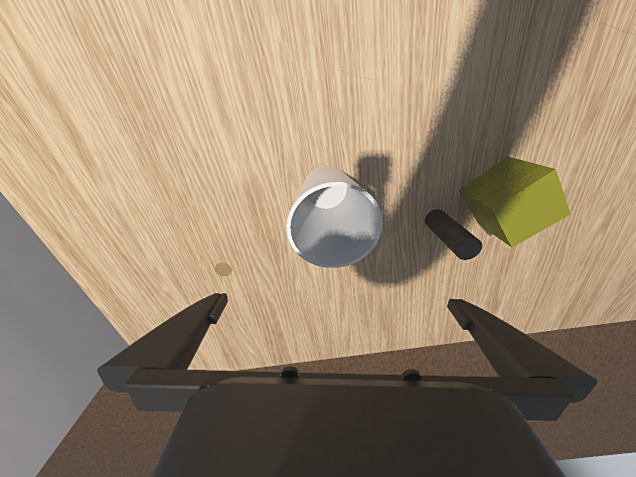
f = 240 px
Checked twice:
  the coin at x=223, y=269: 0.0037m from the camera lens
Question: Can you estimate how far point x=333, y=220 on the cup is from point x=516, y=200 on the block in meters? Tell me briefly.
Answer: Looks like 0.186m.

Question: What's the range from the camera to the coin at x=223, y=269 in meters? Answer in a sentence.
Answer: 0.0037m can't be right. It looks like about 0.343m.

